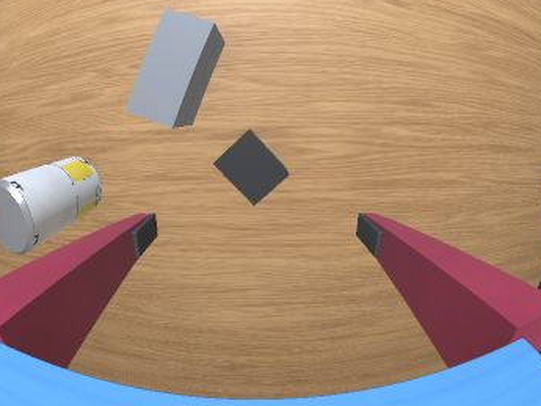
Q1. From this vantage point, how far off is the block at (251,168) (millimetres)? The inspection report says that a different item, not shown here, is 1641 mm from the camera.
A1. About 244 mm.

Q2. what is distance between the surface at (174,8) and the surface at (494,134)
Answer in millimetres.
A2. About 395 mm.

